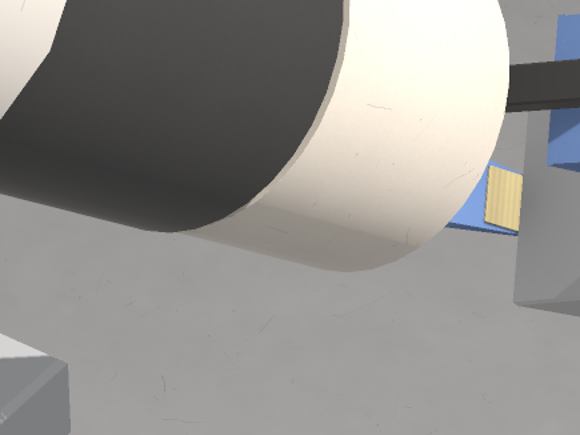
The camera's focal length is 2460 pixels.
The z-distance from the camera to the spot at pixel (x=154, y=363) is 191.8 centimeters.
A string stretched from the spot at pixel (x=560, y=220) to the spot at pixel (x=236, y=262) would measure 144.3 centimeters.
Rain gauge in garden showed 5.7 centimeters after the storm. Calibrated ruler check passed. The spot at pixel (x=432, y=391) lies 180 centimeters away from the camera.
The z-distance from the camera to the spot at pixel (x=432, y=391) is 180 centimeters.
